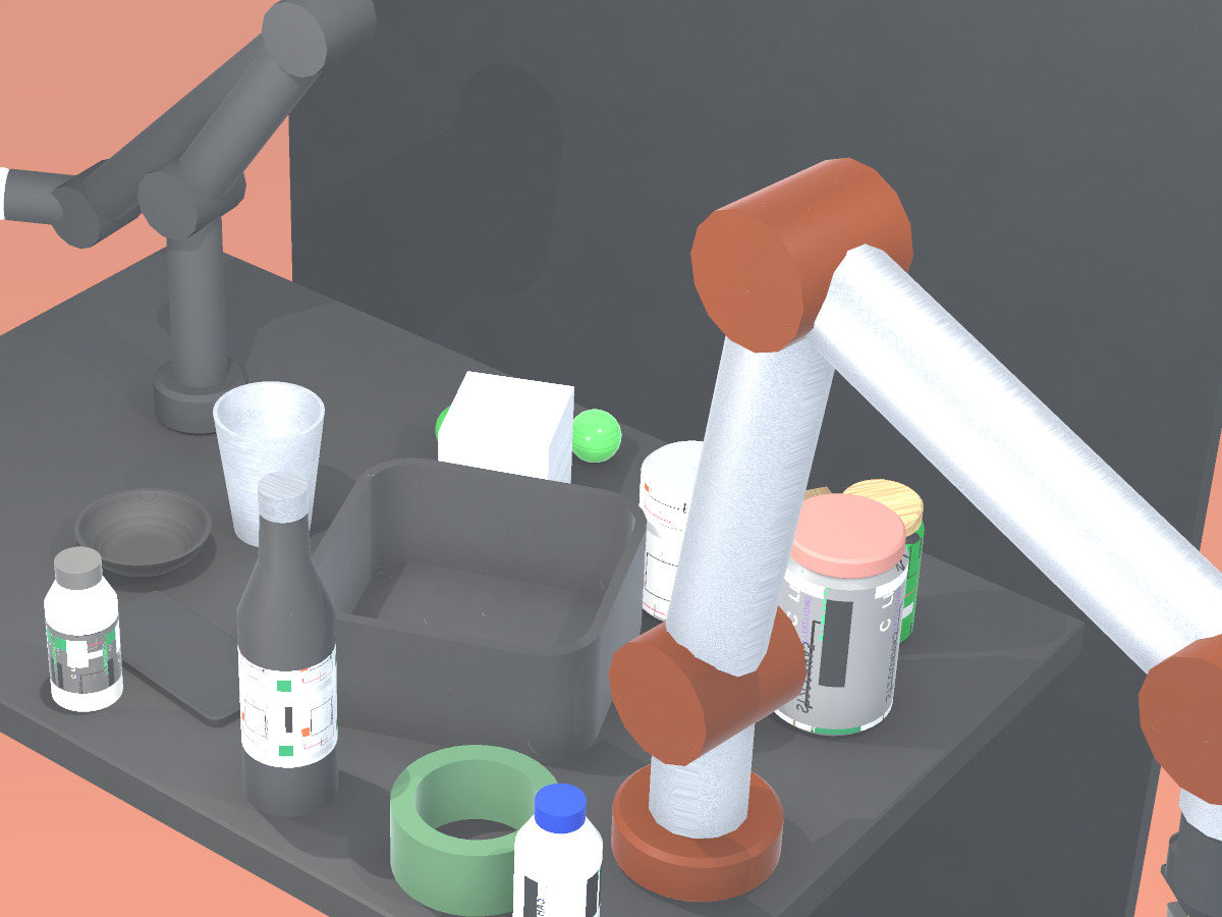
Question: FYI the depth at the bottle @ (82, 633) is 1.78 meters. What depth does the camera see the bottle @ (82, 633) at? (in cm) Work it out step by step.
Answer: Distance from the camera = 178.0 cm (your figure)
No estimate is needed, so the answer is 178.0 cm.
